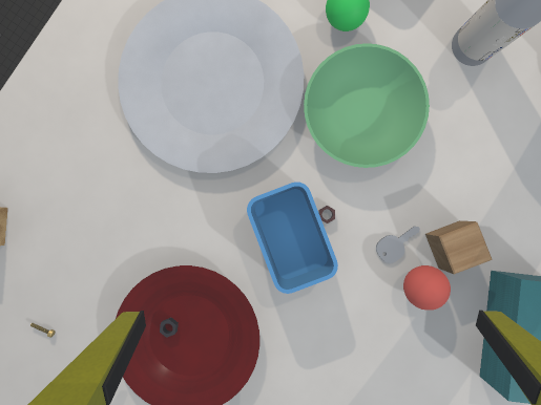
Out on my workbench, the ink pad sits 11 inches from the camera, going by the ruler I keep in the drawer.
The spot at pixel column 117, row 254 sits 16 inches from the camera.
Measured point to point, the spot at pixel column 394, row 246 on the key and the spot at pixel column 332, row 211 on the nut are 2.9 inches apart.
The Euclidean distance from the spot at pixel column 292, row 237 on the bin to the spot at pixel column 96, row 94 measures 10.1 inches.
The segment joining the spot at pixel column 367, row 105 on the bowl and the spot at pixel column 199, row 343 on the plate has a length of 11.8 inches.
